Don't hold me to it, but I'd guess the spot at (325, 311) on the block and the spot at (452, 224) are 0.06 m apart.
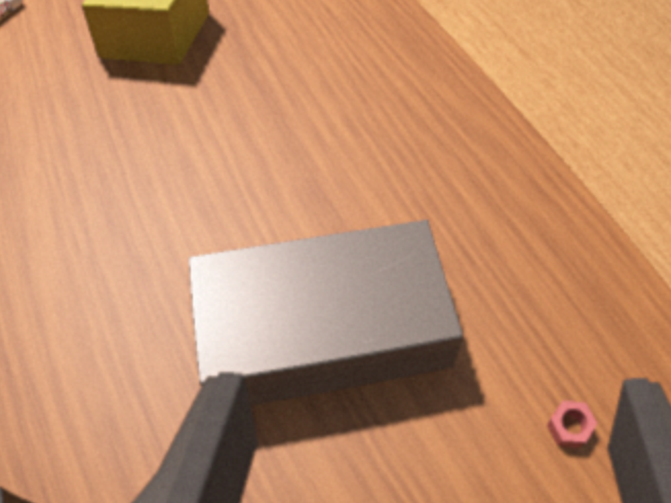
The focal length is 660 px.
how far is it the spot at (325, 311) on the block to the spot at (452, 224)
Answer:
0.07 m
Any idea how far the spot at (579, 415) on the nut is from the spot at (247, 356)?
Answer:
0.1 m
